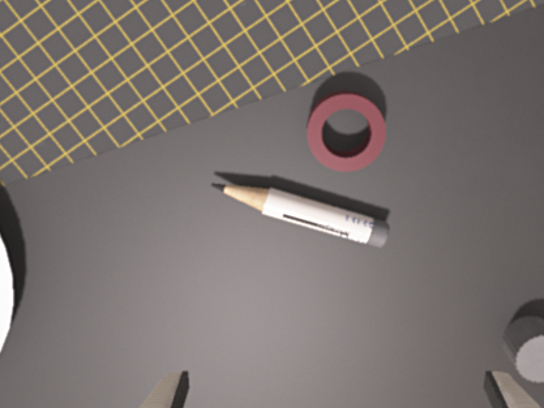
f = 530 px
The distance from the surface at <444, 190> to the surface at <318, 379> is 17.5 cm.
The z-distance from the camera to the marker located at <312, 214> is 34.9 cm.
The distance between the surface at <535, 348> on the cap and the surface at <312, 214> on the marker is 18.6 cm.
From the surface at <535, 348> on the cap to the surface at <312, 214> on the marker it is 18.6 cm.
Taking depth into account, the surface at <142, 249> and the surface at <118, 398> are 12.7 cm apart.
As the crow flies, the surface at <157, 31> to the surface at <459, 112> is 20.4 cm.
